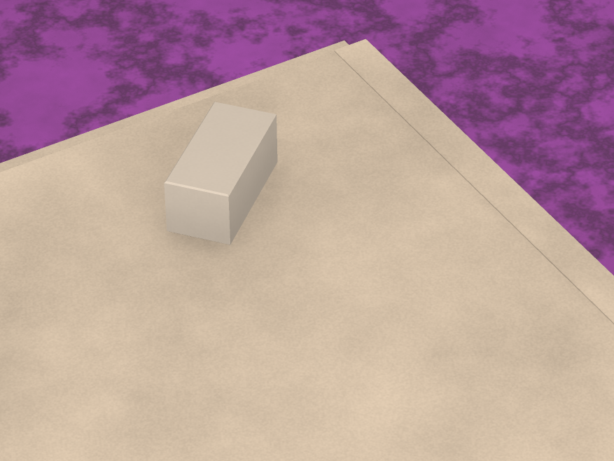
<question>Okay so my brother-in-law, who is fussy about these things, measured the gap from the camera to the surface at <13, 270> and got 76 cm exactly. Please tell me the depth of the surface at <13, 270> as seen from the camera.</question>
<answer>76 cm</answer>
